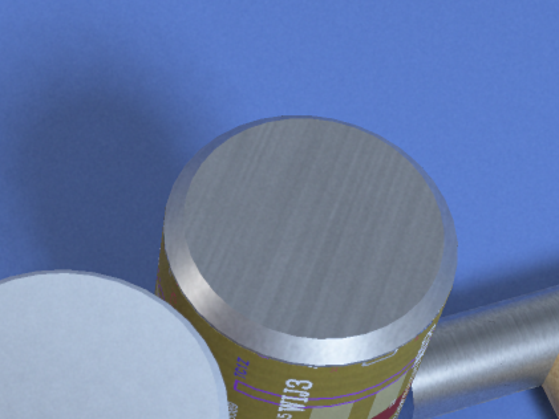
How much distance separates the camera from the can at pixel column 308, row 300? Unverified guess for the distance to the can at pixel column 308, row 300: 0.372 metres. around 0.348 metres
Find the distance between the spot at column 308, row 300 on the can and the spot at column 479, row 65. around 0.223 metres
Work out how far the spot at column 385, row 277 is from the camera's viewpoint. around 0.353 metres
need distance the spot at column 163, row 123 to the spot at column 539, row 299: around 0.133 metres
